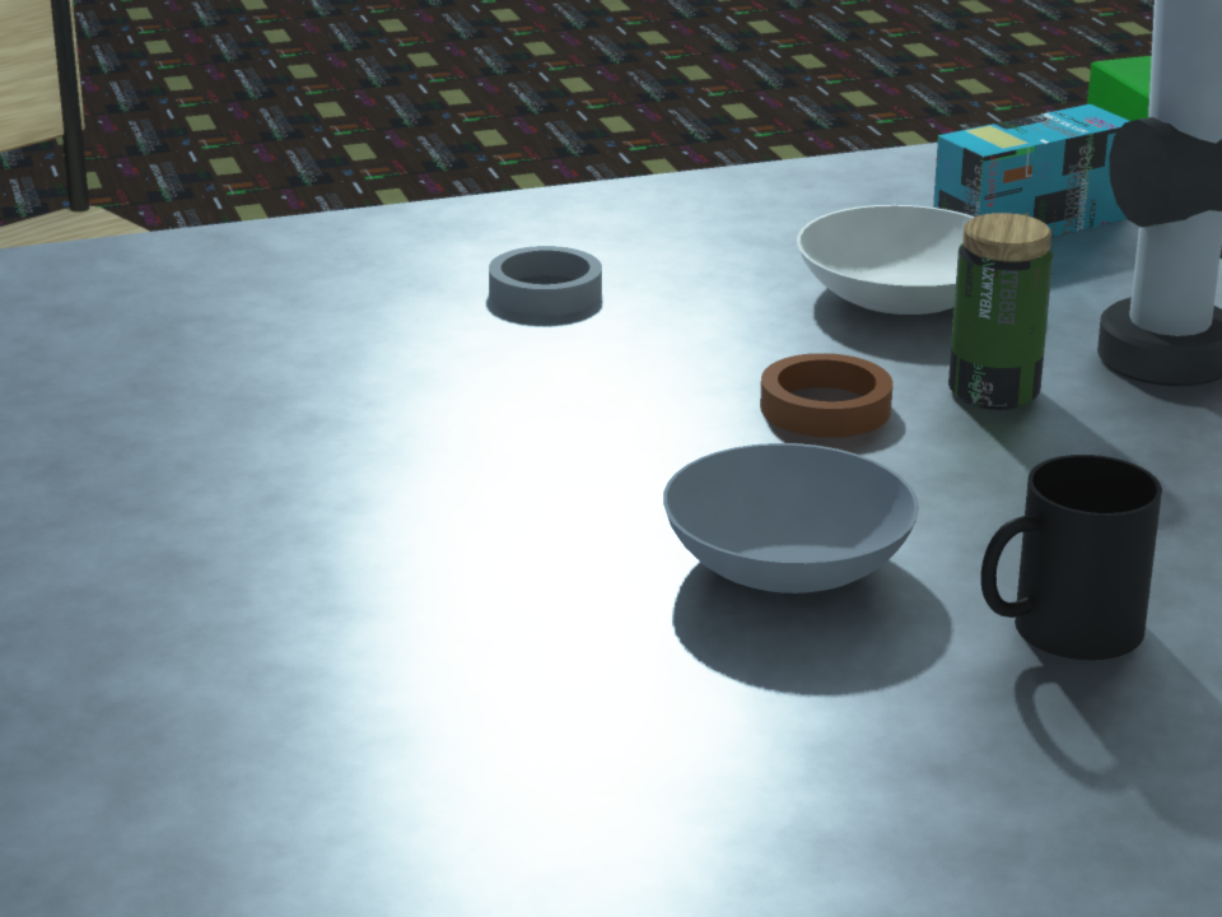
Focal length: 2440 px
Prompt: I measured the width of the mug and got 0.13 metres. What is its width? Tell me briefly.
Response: 0.13 metres

